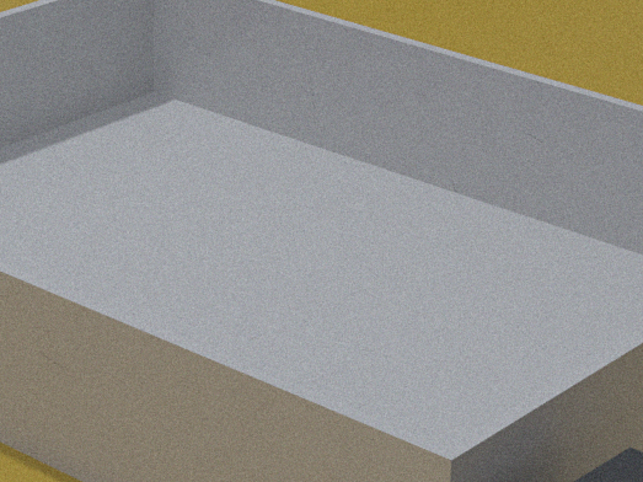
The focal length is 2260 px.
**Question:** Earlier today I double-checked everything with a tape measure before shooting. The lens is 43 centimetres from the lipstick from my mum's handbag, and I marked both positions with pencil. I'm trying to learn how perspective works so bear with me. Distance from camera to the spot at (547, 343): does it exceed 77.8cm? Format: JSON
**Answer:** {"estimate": false}

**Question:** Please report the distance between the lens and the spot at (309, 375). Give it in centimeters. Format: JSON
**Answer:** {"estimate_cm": 59.9}

